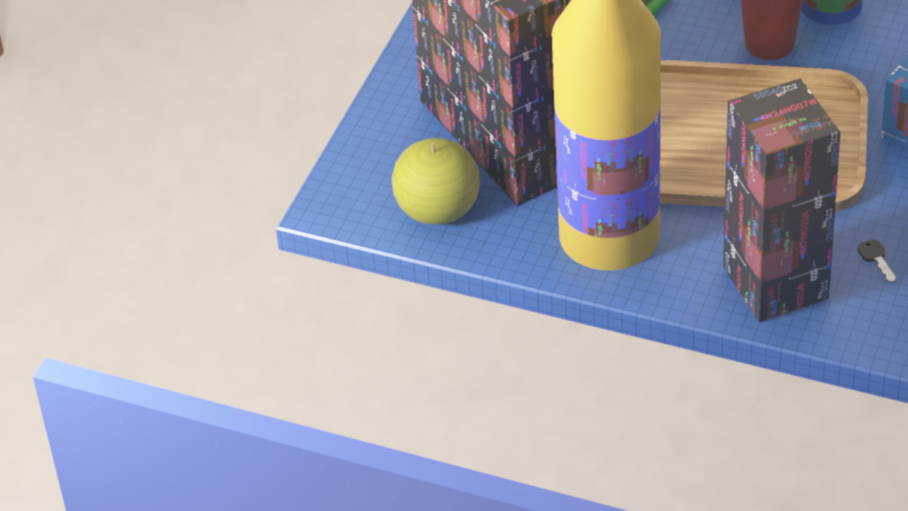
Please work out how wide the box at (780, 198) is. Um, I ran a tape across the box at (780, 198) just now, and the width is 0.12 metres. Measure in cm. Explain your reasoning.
True size = 12.0 cm (from the question)
No estimate is needed, so the answer is 12.0 cm.
